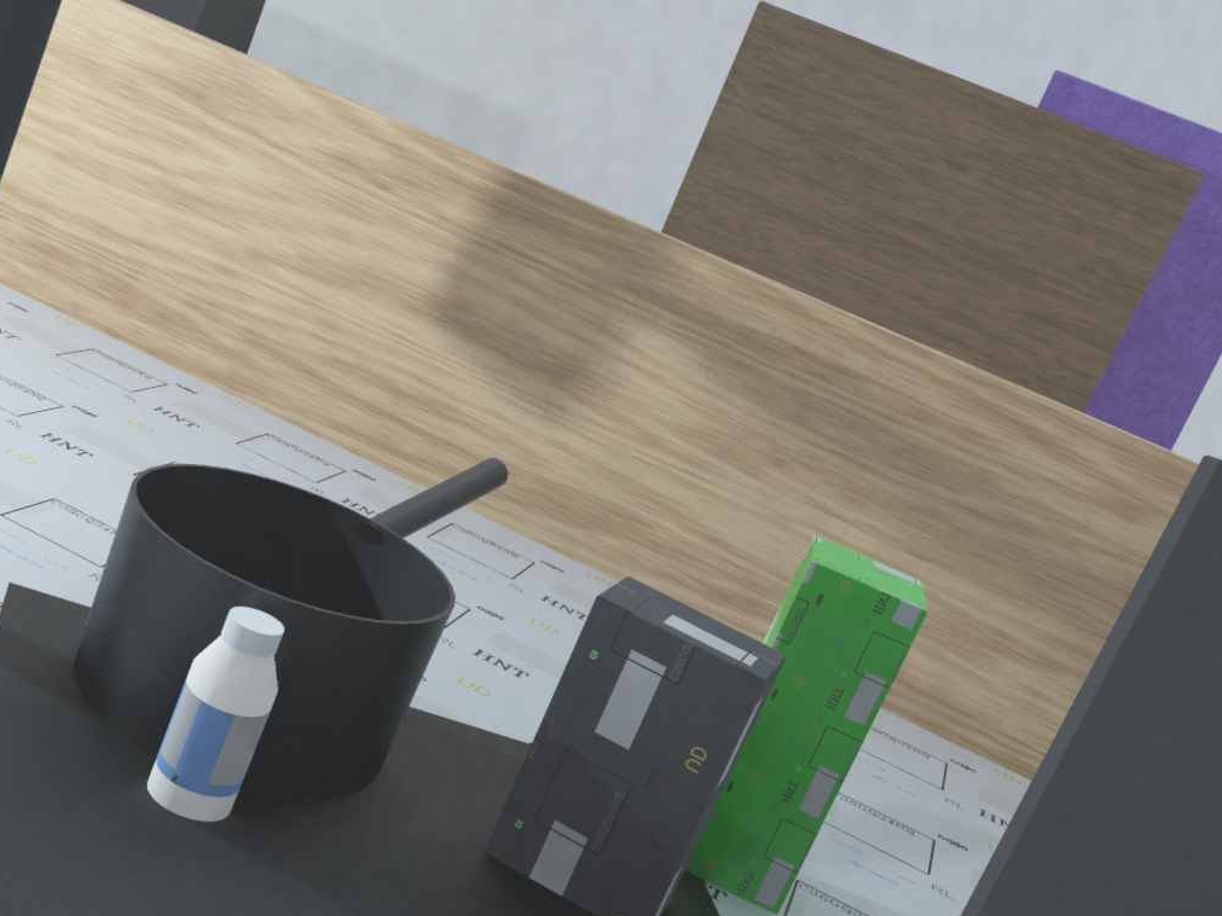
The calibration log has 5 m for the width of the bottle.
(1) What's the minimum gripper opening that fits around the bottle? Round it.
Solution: About 5 cm, going by the photo. Is 5 m a typo?
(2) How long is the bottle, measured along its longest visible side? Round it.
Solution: 11 cm.
